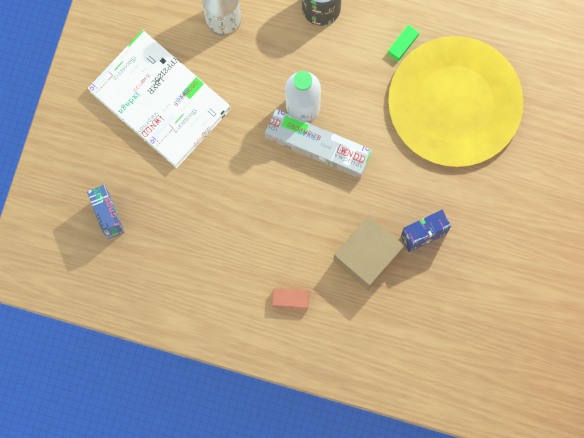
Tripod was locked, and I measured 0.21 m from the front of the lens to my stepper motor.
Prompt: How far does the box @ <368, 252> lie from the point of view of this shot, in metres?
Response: ~2.59 m

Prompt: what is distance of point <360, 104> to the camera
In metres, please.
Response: ~2.71 m

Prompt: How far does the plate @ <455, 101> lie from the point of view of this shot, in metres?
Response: ~2.7 m

